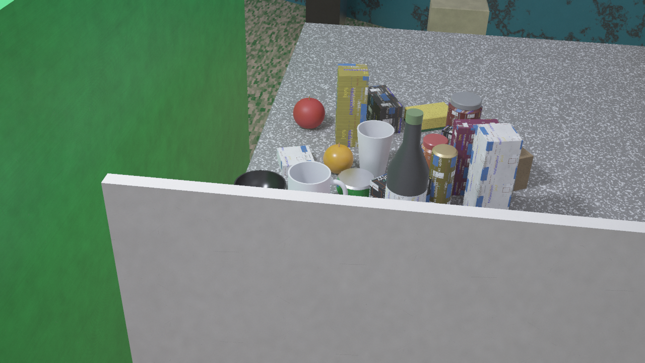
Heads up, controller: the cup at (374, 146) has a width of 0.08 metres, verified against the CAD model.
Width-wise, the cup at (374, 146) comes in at 0.08 metres.
